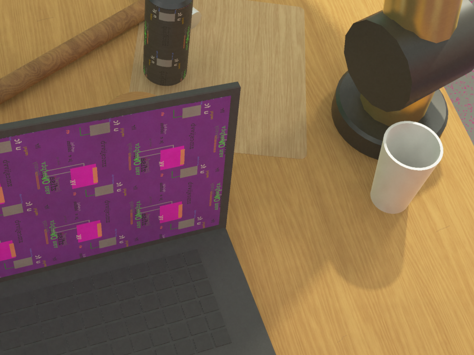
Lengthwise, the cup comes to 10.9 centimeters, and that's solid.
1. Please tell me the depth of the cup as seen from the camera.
90.5 centimeters
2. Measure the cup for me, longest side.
10.9 centimeters
